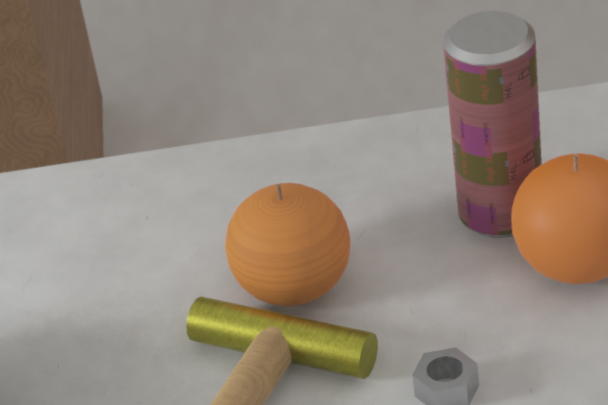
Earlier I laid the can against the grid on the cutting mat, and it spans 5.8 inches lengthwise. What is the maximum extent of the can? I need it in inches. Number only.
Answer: 5.8
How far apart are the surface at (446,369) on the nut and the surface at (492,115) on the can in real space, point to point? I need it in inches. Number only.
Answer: 6.3
